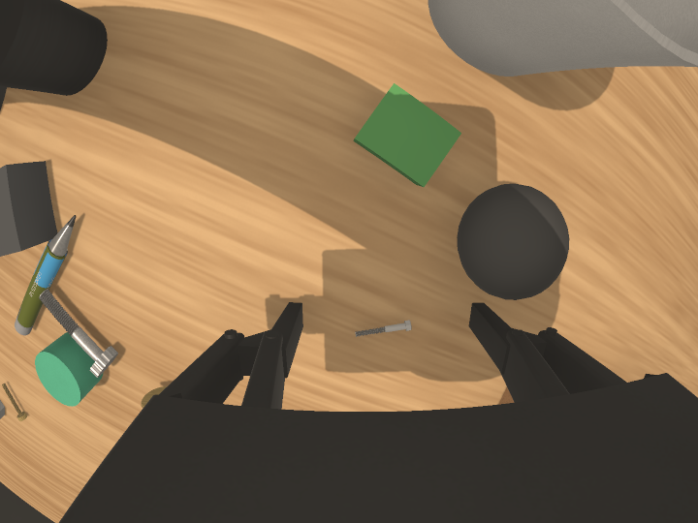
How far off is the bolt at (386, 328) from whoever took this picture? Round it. Roughly 0.15 meters from the viewpoint.
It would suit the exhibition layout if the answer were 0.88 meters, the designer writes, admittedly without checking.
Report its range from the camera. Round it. Close to 0.15 meters.
